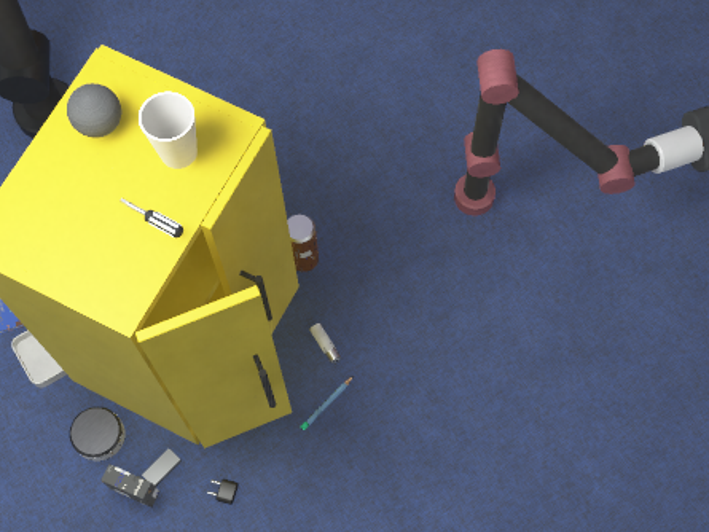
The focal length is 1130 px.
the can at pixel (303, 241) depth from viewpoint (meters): 1.85
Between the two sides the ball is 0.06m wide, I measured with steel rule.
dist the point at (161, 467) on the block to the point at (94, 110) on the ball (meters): 0.65
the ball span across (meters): 0.06
